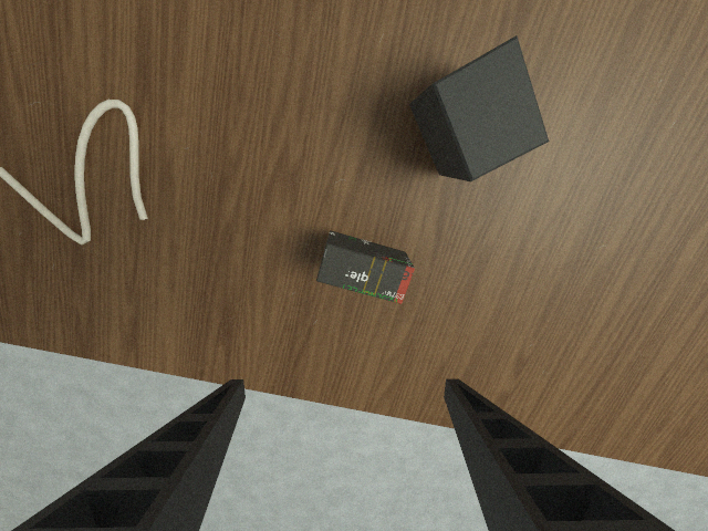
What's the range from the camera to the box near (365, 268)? Approx. 212 mm
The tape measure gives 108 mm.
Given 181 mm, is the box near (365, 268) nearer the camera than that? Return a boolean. True
